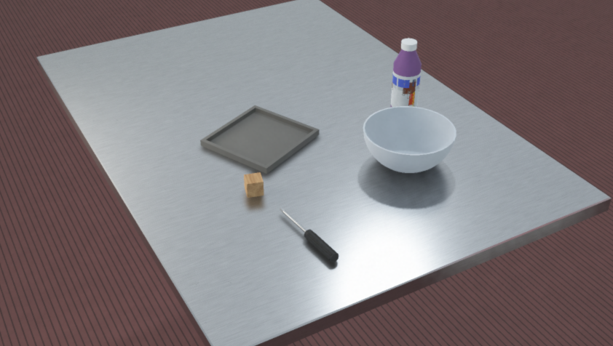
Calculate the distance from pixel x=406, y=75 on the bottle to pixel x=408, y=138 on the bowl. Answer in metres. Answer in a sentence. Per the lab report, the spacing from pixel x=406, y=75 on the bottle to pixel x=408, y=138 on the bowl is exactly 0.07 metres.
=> I get 0.07 metres.
